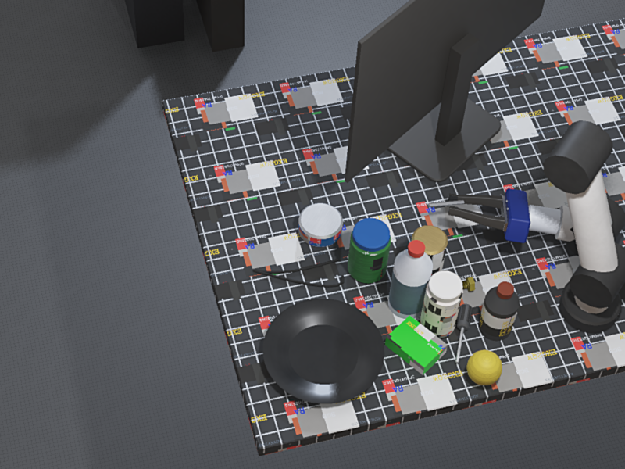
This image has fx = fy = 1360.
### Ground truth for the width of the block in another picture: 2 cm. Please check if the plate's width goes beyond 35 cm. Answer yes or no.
no

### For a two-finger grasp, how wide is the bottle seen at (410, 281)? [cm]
6 cm

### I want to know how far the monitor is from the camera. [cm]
254 cm

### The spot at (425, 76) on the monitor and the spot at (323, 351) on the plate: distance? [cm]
55 cm

